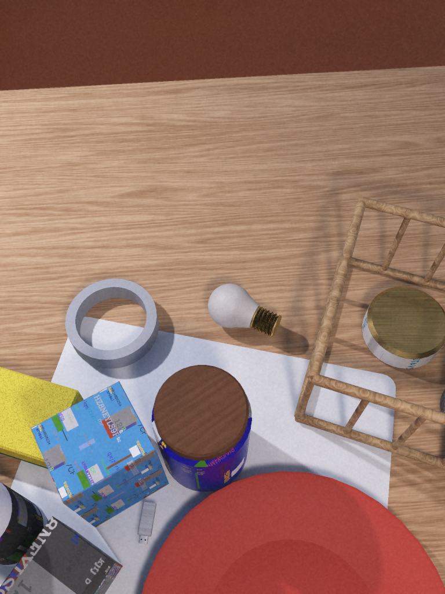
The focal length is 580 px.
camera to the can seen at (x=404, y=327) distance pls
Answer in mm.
600
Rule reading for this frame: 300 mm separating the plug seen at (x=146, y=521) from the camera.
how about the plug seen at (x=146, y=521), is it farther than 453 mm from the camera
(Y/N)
N
